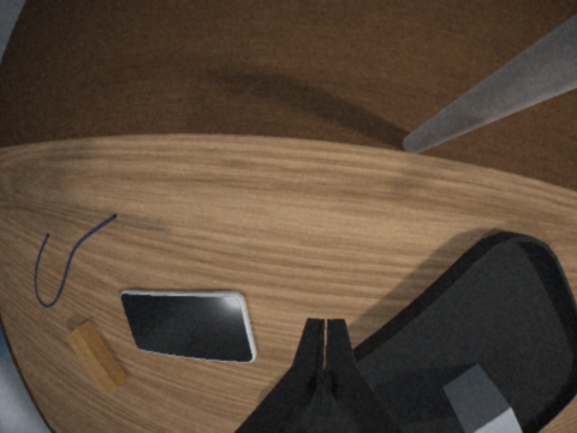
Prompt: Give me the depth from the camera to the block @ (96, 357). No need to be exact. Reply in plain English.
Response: 24 centimeters from the camera.

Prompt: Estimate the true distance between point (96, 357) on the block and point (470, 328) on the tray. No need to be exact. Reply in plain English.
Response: ~41 centimeters

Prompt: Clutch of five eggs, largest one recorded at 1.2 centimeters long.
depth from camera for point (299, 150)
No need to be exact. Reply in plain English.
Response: Approximately 20 centimeters.

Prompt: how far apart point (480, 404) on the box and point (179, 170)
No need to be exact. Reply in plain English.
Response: ~32 centimeters

